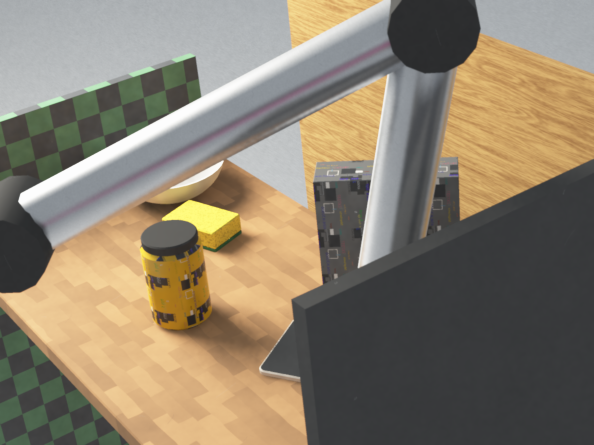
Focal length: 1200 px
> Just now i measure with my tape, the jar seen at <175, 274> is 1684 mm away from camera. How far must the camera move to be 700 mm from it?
984 mm
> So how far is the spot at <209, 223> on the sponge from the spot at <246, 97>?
801 mm
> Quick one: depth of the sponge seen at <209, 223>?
1929 mm
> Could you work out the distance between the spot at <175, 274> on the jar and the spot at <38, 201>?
521 mm
